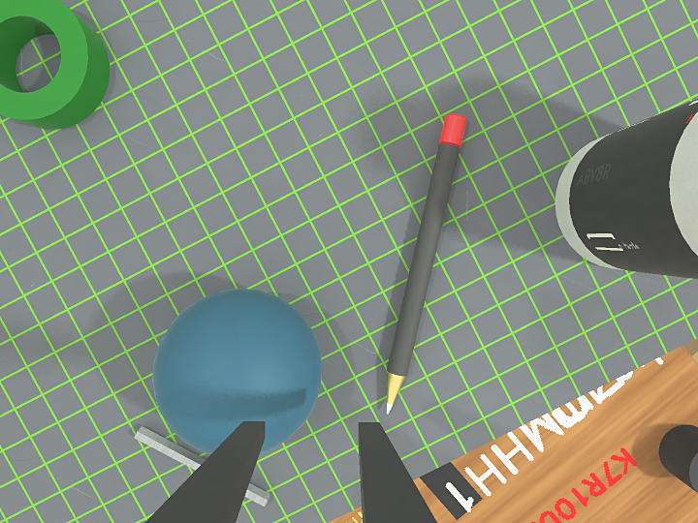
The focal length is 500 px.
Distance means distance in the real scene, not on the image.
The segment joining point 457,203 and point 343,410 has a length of 0.112 m.
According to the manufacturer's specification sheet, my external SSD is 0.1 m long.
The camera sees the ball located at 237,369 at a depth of 0.17 m.
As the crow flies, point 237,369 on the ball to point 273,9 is 0.164 m.
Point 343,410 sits 0.237 m from the camera.
